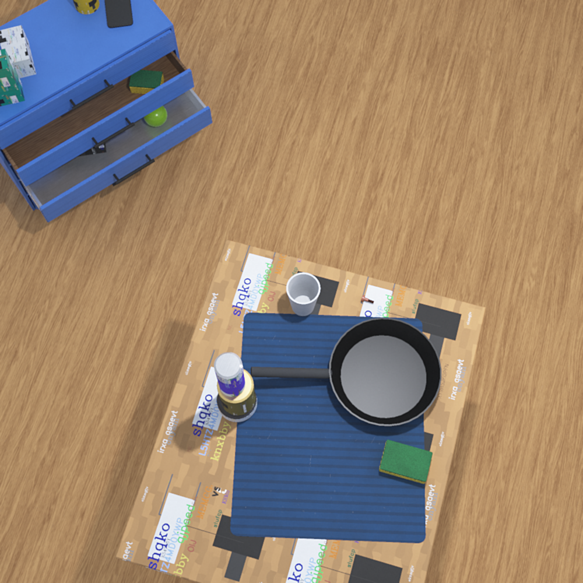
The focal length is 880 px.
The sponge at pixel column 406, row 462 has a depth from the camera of 6 feet.
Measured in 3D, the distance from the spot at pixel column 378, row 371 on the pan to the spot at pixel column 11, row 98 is 4 feet.
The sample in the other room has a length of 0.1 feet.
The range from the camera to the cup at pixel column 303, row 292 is 6 feet.
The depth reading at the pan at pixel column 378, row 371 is 6 feet.
